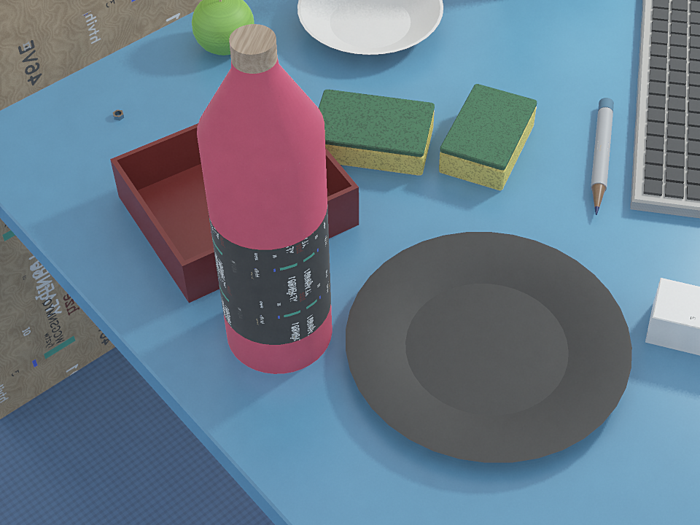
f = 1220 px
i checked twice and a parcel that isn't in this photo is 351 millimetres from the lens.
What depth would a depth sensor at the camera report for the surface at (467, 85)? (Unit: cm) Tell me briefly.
The surface at (467, 85) is at a depth of 121.3 cm.
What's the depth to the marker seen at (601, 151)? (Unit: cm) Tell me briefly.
Relative to the camera, the marker seen at (601, 151) sits at a depth of 113.2 cm.
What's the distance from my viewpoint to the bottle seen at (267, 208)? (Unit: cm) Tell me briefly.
The depth of the bottle seen at (267, 208) is 84.1 cm.
